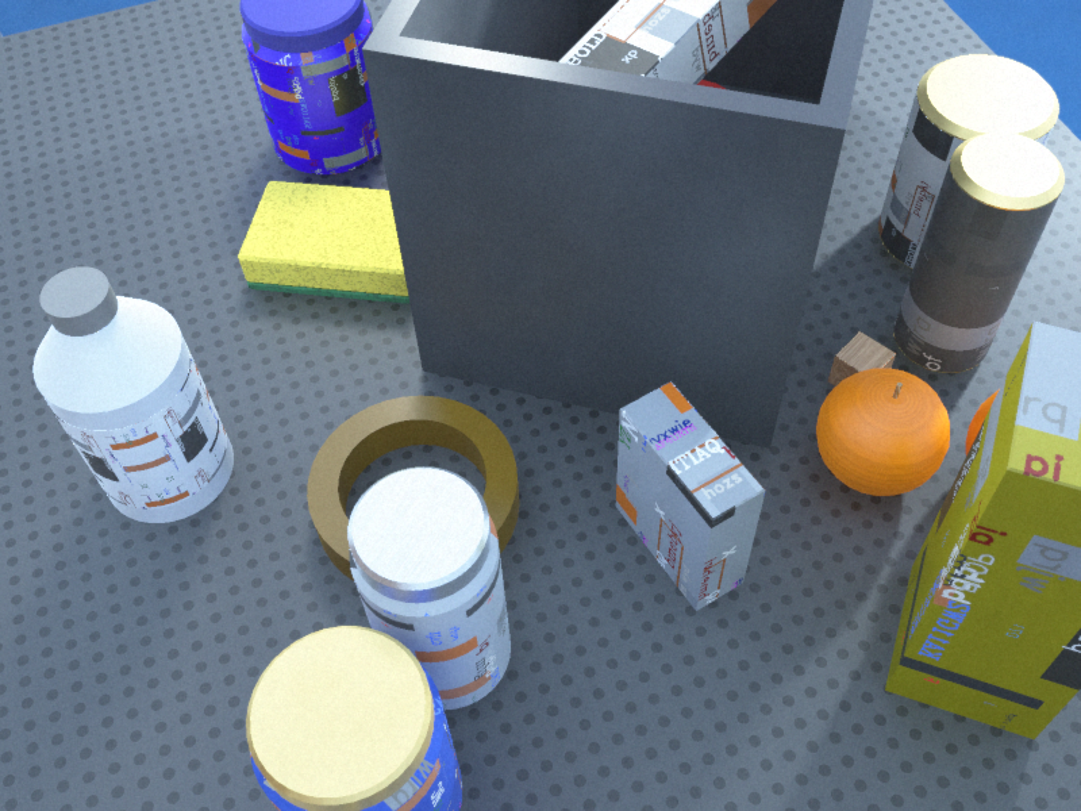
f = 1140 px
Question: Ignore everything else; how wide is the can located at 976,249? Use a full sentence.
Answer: The physical width of the can located at 976,249 comes out to 0.052 meters.

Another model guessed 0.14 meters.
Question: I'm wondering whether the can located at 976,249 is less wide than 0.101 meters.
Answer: yes

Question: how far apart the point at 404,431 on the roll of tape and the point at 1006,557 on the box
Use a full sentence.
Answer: The 3D distance between the point at 404,431 on the roll of tape and the point at 1006,557 on the box comes to 0.314 meters.

